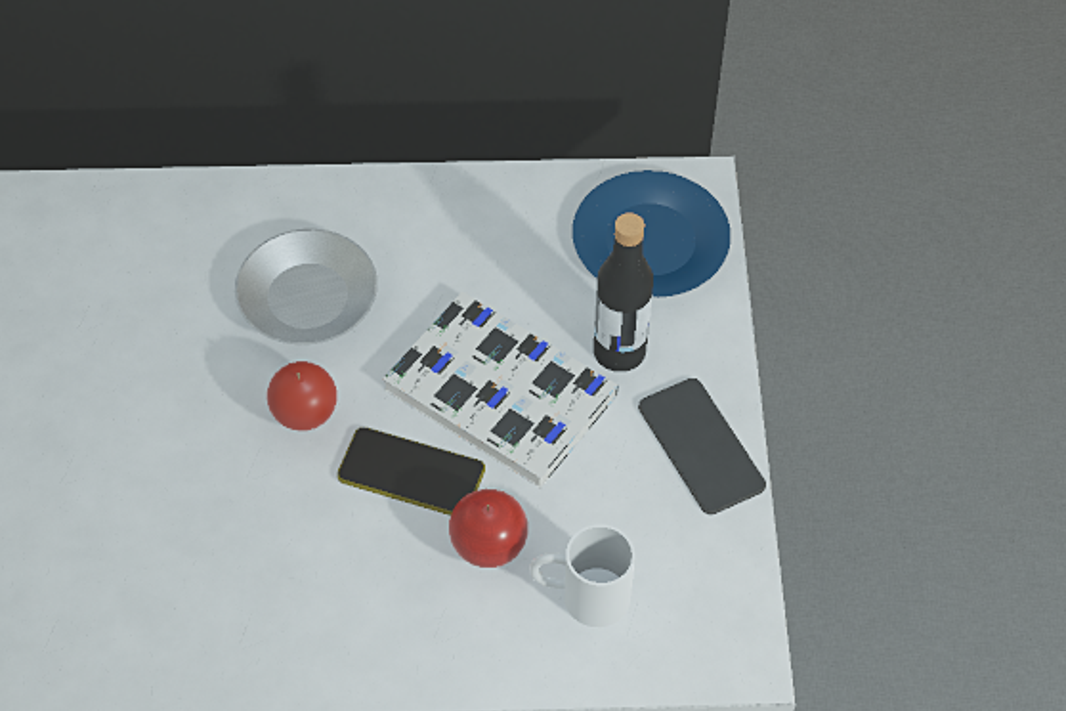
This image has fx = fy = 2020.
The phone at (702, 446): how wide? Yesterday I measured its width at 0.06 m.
0.06 m
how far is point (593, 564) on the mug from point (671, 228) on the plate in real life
0.36 m
